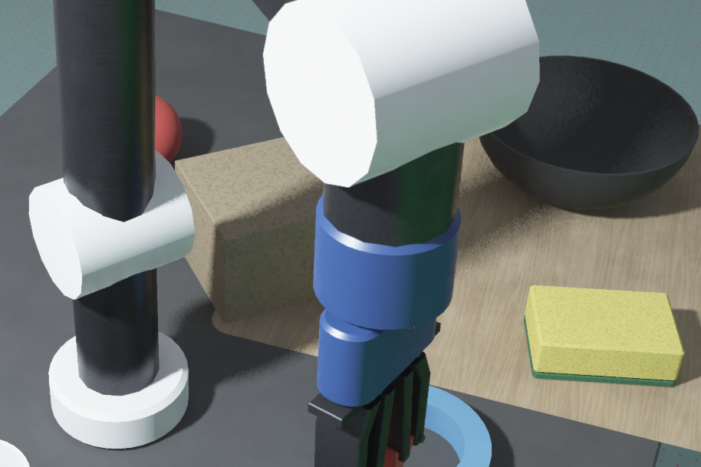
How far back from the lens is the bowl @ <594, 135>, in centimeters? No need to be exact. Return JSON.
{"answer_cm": 123}

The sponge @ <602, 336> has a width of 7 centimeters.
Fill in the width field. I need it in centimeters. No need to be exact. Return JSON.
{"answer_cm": 7}

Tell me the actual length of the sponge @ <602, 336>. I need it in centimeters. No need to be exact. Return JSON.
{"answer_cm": 11}

